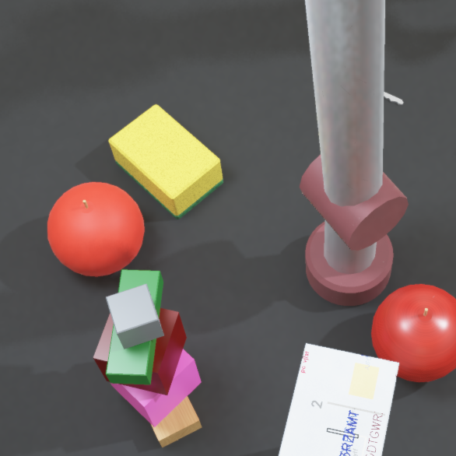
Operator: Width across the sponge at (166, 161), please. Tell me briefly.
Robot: 6.7 centimeters, roughly.
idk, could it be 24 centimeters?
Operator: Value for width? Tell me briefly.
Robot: I'd say 6.7 centimeters.
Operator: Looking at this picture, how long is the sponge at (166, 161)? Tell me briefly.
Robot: Roughly 9.9 centimeters at its longest.
